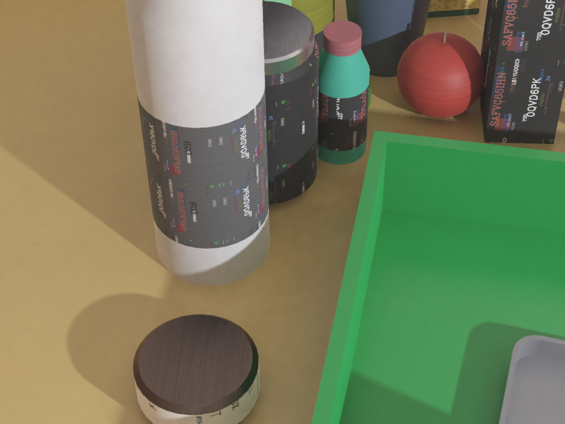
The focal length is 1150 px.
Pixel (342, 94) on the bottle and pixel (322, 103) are 22 mm apart.
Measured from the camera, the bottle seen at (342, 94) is 909 mm away.
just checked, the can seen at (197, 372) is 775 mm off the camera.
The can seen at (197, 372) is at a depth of 775 mm.
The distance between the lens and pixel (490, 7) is 974 mm.
